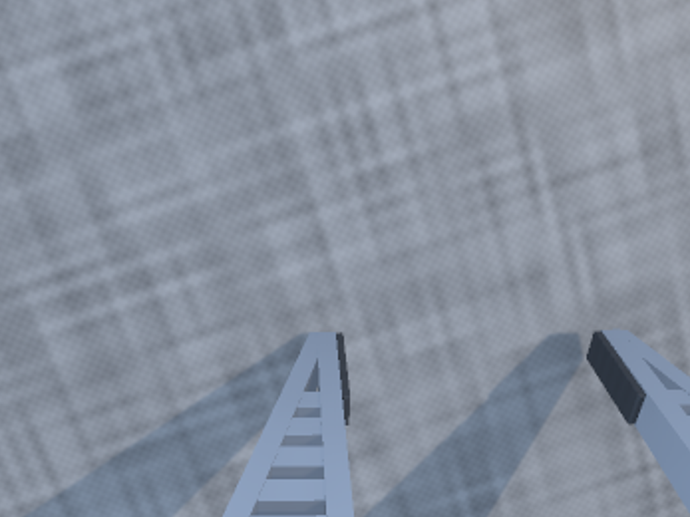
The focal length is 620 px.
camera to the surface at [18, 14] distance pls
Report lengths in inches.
3.2
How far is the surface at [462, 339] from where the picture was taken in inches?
4
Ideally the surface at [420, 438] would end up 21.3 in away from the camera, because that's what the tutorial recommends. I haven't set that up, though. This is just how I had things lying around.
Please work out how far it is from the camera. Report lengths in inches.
4.1
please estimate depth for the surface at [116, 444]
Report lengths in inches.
3.8
